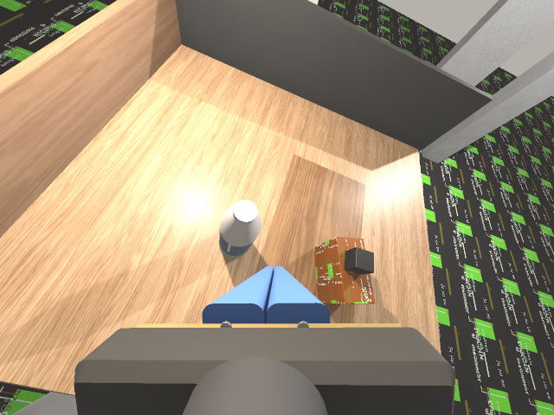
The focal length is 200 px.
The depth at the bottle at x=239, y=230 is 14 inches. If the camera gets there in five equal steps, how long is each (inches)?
That would be 2.8 inches.

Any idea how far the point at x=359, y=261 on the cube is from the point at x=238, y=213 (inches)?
Straight line: 10.9 inches.

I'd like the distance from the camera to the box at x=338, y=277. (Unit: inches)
It's 18 inches away.

